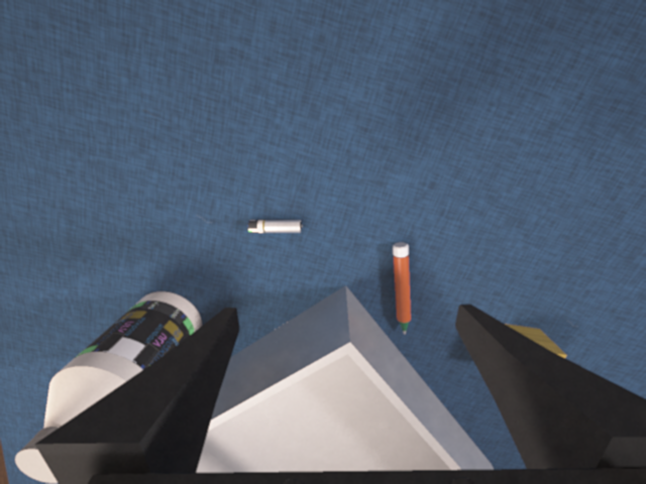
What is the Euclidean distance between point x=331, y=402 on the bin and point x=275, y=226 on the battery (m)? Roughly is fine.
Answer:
about 0.22 m
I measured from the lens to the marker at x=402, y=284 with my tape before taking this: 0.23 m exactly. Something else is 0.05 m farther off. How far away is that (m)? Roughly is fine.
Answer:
0.28 m
